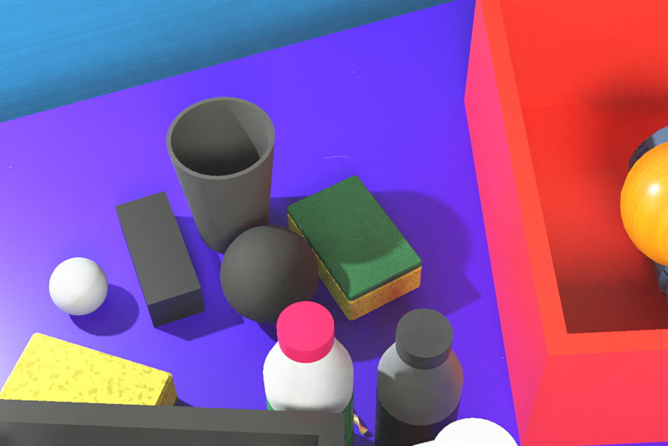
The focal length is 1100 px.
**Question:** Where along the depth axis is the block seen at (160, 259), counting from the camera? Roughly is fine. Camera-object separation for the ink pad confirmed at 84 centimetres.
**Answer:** It's 76 centimetres away.

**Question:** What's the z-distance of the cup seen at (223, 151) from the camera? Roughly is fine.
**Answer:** It's about 78 centimetres away.

